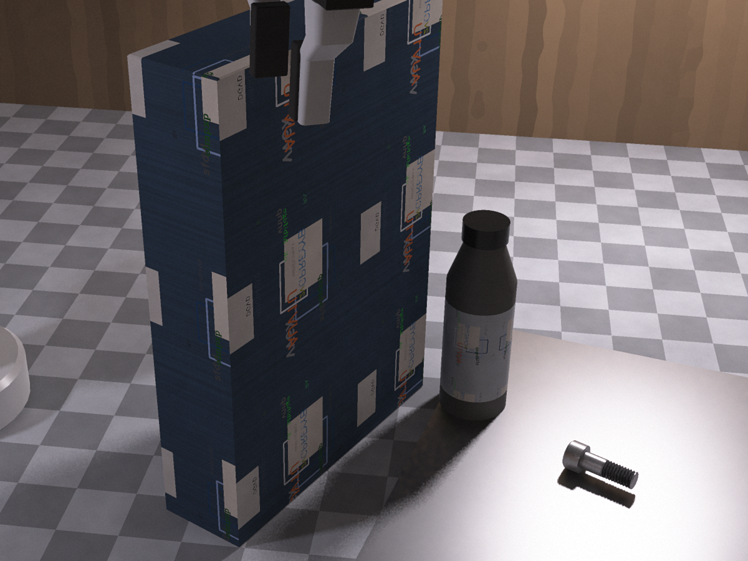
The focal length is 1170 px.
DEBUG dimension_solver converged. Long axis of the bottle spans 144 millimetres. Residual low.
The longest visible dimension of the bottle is 144 millimetres.
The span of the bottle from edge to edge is 44 millimetres.
